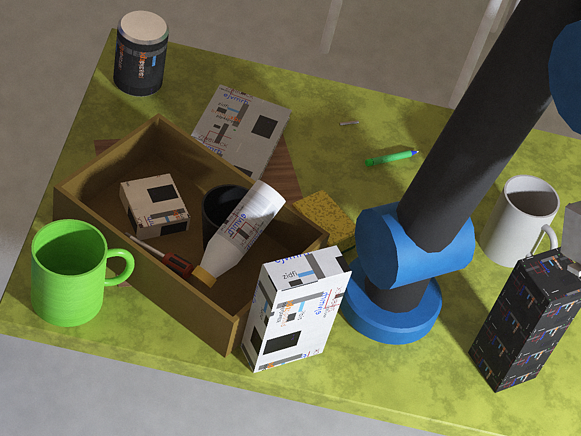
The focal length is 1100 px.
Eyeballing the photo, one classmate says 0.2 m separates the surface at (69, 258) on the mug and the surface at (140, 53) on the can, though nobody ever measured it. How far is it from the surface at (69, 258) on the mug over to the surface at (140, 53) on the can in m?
The distance from the surface at (69, 258) on the mug to the surface at (140, 53) on the can is 0.3 m.
